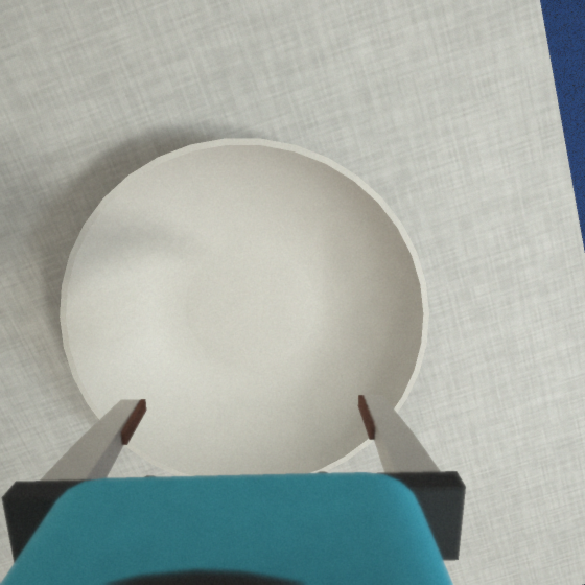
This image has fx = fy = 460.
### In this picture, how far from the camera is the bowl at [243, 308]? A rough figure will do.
The camera sees the bowl at [243, 308] at a depth of 27 centimetres.

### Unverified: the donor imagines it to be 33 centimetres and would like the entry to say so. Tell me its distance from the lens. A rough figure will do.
Measured from the camera, the bowl at [243, 308] is 27 centimetres away.

